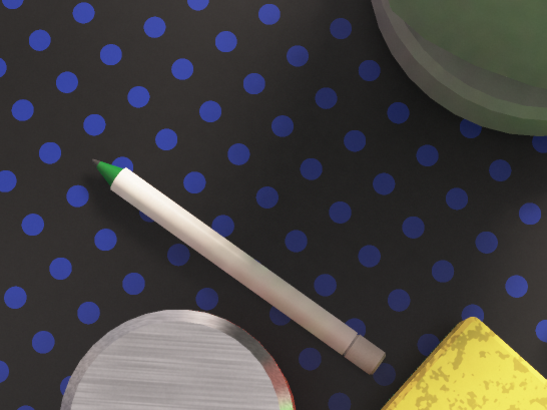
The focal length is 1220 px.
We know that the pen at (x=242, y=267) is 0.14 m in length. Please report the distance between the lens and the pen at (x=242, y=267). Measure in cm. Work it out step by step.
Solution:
Actual size ≈ 14.0 cm (as stated)
Endpoints: (92, 159), (379, 365)
Size in the image = √((379 - 92)² + (365 - 159)²) = 353 px
Distance = focal length × actual size / size in the image = 1220 × 14.0 / 353 = 48.4 cm
